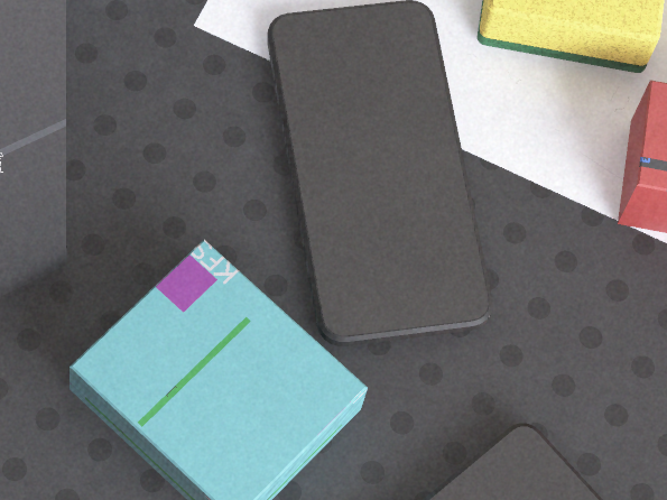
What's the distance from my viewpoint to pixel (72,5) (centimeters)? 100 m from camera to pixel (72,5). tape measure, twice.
100 m can't be right. It looks like about 104.6 cm.

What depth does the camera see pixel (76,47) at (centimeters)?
103.9 cm

